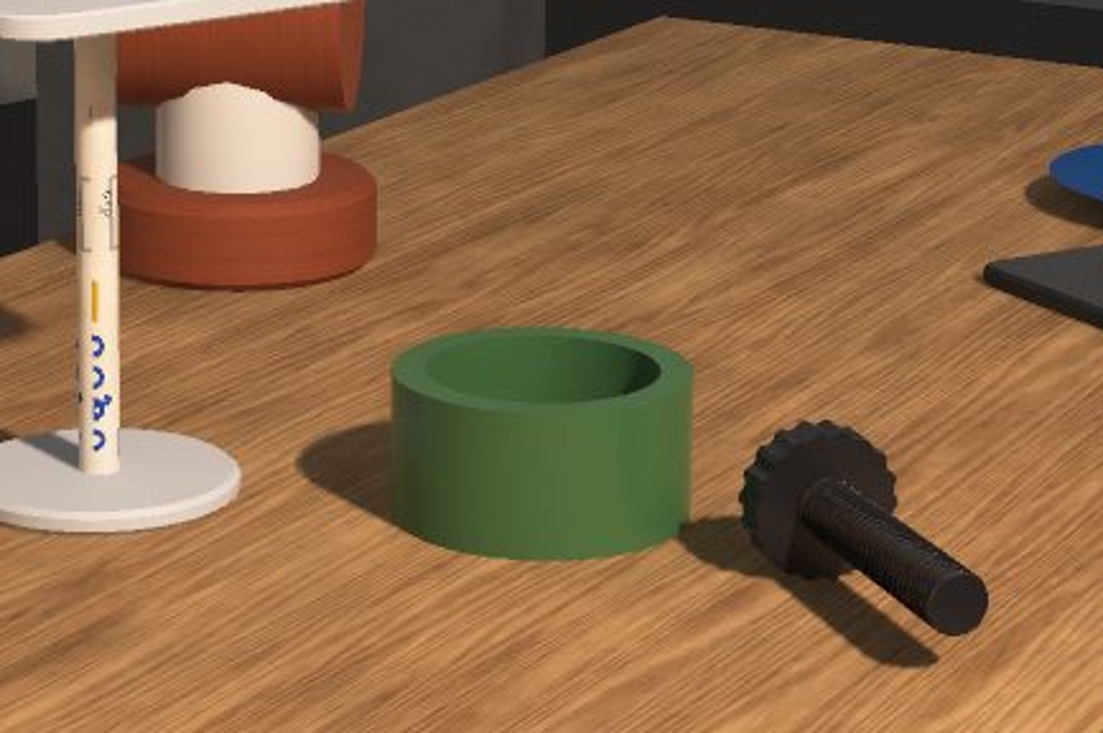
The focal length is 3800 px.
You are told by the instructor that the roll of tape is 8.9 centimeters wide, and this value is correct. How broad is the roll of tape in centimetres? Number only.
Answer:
8.9
